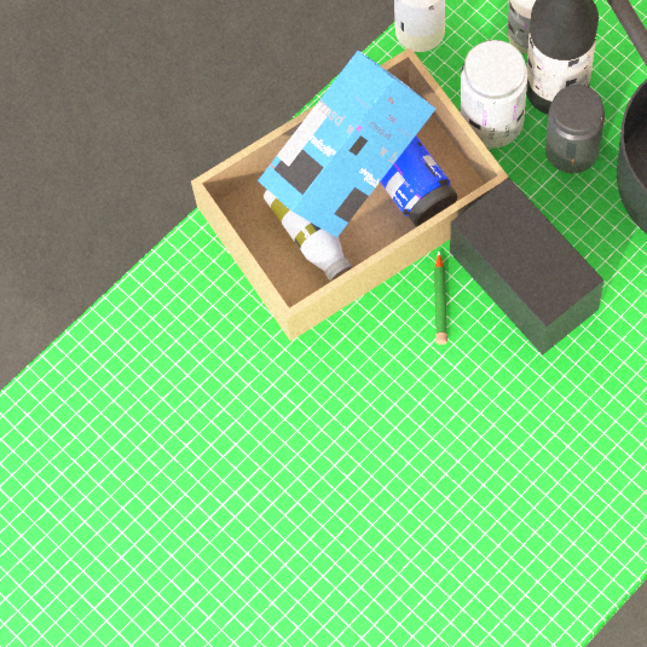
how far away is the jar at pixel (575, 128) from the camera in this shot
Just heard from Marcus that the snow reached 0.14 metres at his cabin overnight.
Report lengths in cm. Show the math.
Actual span ≈ 6.2 cm
Opposite edges: (547, 125), (601, 131)
Apparent span = √((601 - 547)² + (131 - 125)²) = 54 px
Focal length ≈ 2310 px
Distance from the camera = focal length · actual span / apparent span = 2310 · 6.2 / 54 = 265.2 cm
